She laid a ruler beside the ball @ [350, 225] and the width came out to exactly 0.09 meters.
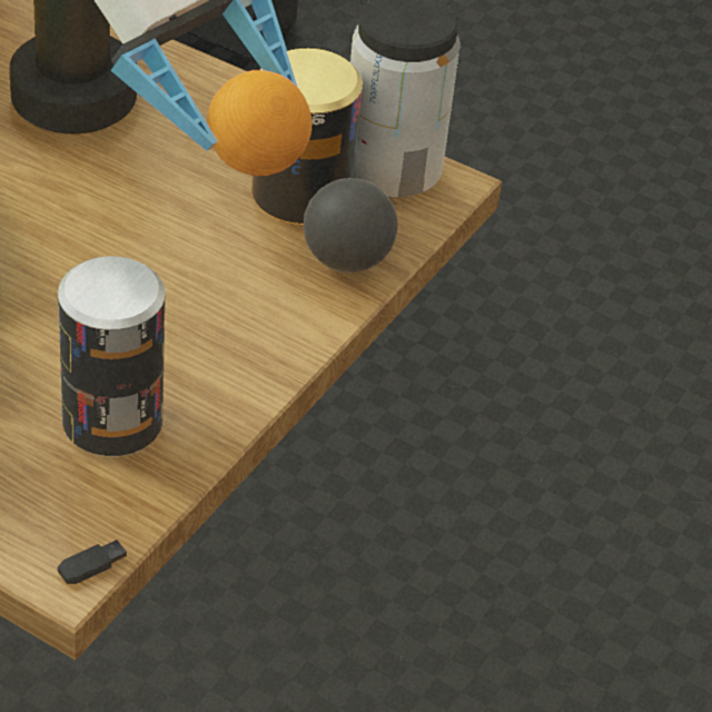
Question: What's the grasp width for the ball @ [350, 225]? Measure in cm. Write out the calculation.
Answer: Actual size ≈ 9.0 cm (given)
There's nothing to calculate: the width is 9.0 cm.
